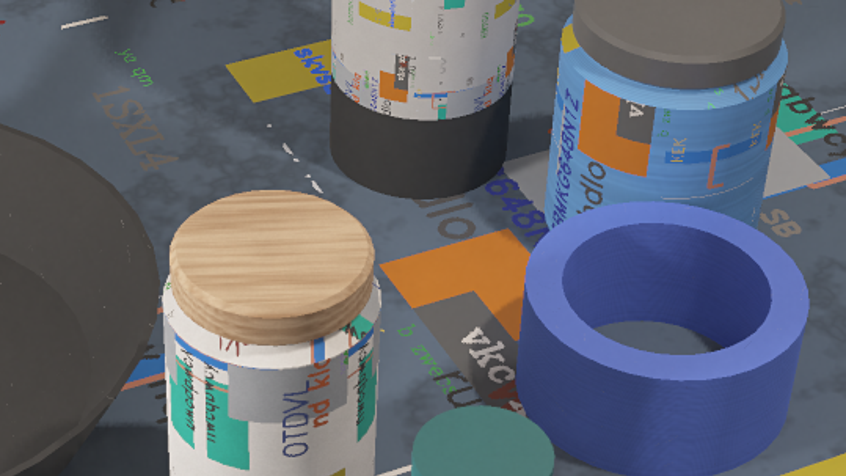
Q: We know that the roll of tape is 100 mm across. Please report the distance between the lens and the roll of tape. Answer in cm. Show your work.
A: Real span = 10.0 cm (given)
Endpoints: (521, 313), (795, 368)
Apparent span = √((795 - 521)² + (368 - 313)²) = 279 px
Focal length ≈ 2200 px
Distance = focal length × real span / apparent span = 2200 × 10.0 / 279 = 78.9 cm
